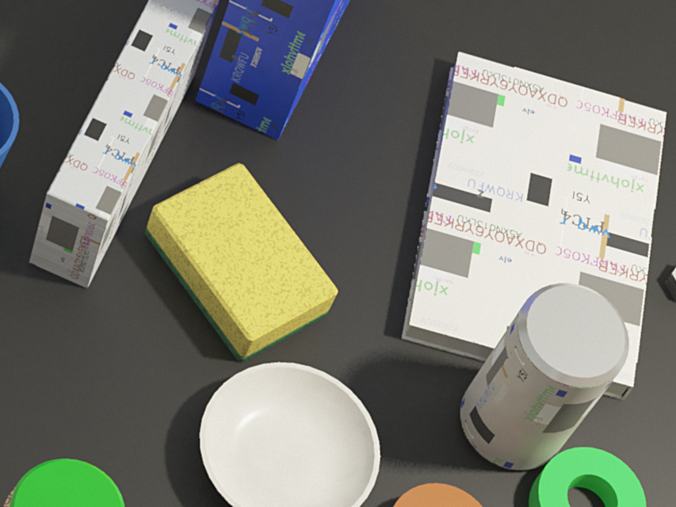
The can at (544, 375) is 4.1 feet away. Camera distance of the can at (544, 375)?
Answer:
4.1 feet.
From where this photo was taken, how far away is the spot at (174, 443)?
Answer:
The camera is 4.3 feet from the spot at (174, 443).
